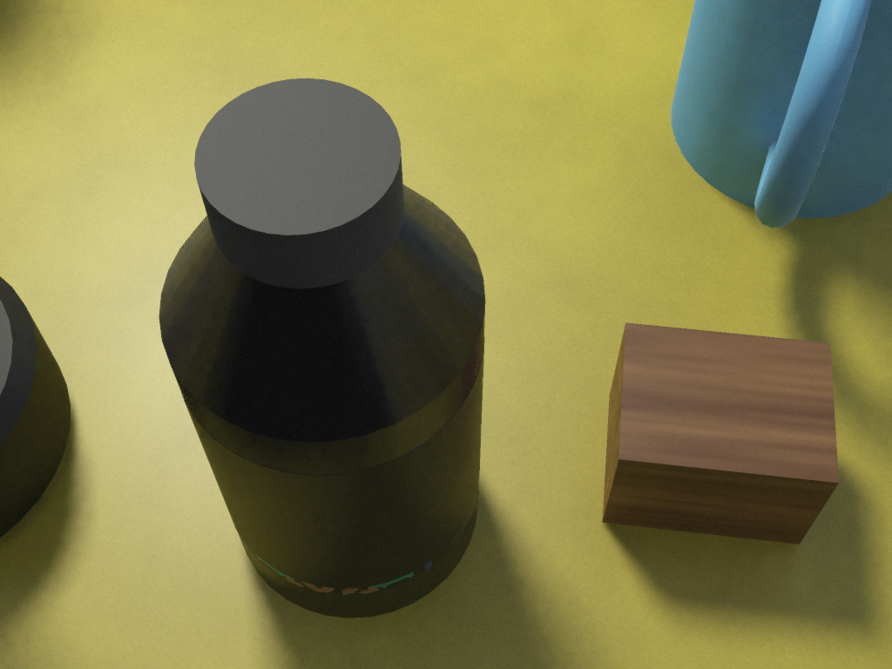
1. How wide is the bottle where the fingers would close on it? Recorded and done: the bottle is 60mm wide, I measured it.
It's 60mm.
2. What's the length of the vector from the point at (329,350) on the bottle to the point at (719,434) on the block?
112mm
